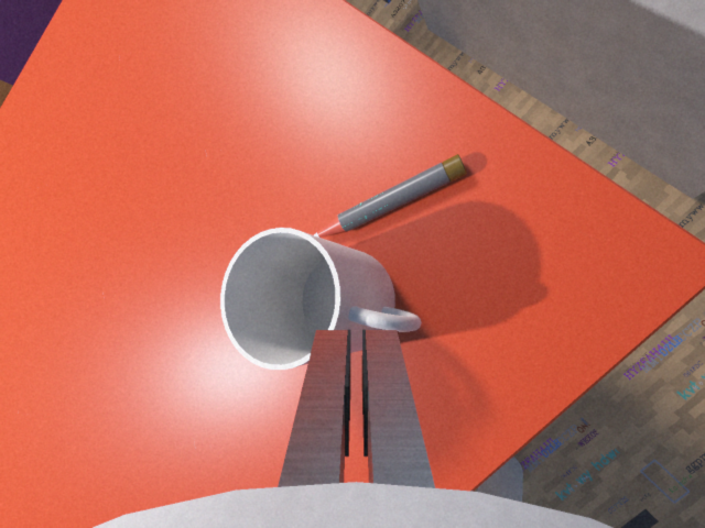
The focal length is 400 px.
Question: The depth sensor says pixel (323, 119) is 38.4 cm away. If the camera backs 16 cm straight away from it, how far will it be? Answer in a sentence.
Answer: That would be 54.4 cm.

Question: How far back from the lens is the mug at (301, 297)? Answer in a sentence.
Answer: The camera is 36.7 cm from the mug at (301, 297).

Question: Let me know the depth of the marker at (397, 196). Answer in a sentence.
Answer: It's 32.8 cm away.

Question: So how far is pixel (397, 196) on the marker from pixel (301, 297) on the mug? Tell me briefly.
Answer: Straight line: 12.6 cm.

